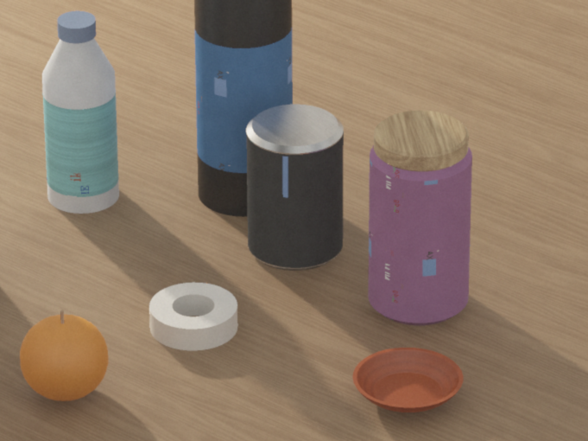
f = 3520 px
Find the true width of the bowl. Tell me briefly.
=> Probably around 0.08 meters.
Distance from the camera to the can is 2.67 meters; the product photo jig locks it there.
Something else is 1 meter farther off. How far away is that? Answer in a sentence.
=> That comes to 3.67 meters.
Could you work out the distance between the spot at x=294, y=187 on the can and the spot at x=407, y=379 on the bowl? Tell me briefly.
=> Straight line: 0.19 meters.
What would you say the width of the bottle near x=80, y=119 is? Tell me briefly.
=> 0.06 meters
